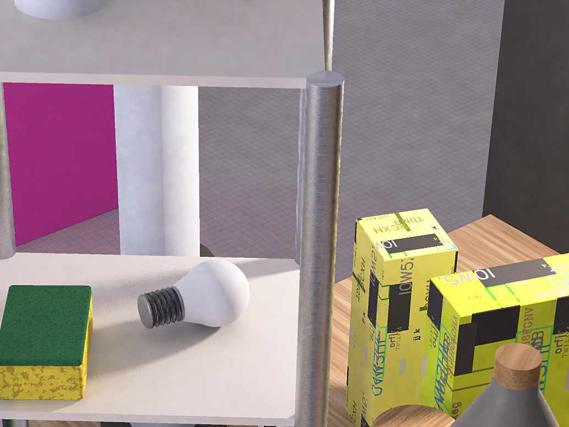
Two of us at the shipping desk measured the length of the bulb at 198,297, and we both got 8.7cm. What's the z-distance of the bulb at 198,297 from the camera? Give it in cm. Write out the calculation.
Real size = 8.7 cm (your figure)
Edge pixels: (140, 295), (249, 292)
Size in the image = sqrt((249 - 140)^2 + (295 - 292)^2) = 109 px
Focal length ≈ 1610 px
Distance = focal length * real size / size in the image = 1610 * 8.7 / 109 = 128.5 cm
